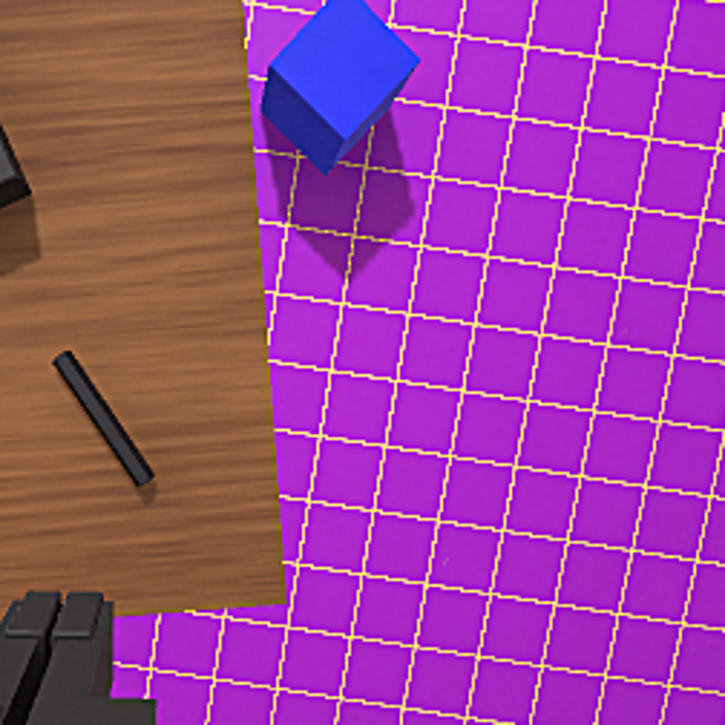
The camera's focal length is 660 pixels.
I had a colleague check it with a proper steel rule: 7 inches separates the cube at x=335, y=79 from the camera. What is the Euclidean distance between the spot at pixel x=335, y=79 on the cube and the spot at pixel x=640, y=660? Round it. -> 7 inches.
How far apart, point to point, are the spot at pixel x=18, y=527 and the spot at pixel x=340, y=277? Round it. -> 5 inches.
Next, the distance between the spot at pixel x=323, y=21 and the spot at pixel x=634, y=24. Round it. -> 4 inches.
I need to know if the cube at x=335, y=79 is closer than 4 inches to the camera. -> No.
